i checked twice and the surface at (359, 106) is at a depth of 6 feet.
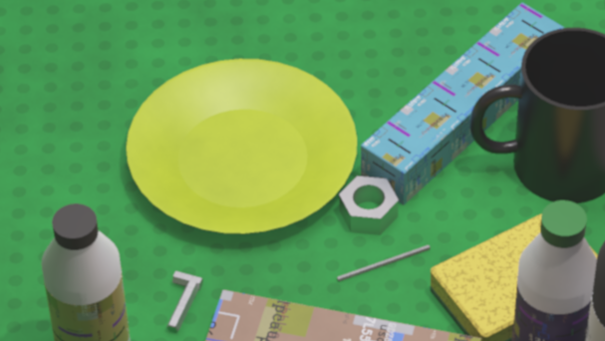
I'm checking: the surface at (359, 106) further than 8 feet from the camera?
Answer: no
